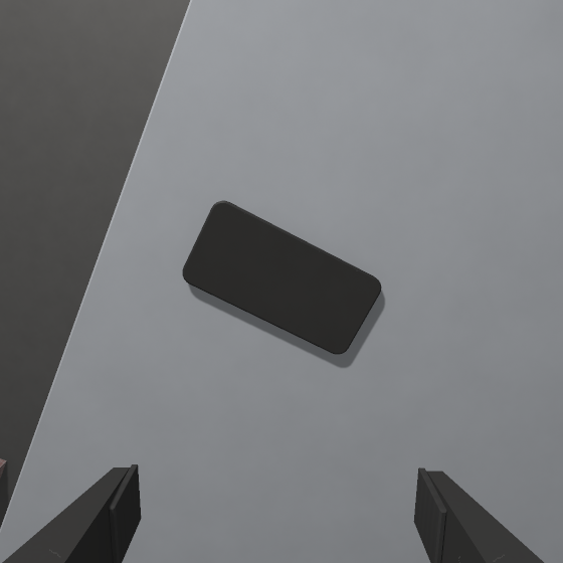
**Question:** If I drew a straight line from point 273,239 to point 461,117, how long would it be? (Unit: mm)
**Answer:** 179

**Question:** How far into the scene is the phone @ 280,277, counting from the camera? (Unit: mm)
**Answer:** 353

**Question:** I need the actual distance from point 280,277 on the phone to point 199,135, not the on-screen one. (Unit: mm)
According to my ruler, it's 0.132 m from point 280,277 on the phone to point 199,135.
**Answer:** 132

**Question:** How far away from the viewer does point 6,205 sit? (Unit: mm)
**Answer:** 1262

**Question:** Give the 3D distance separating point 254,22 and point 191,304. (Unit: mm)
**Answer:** 228

